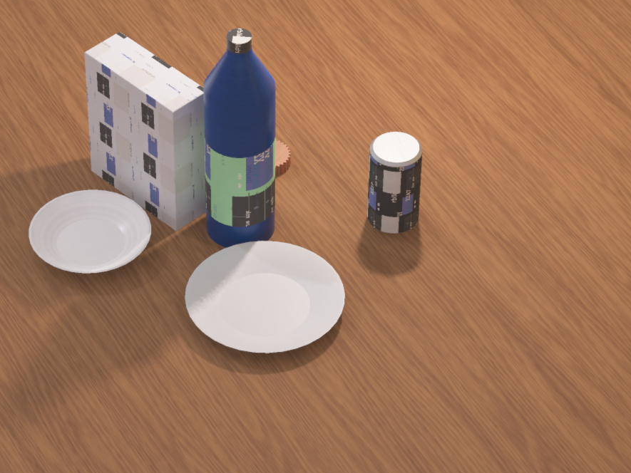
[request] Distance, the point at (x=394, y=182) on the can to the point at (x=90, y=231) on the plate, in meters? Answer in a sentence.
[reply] They're about 0.39 m apart.
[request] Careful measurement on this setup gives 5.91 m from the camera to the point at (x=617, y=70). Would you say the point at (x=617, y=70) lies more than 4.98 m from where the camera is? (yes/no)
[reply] Yes.
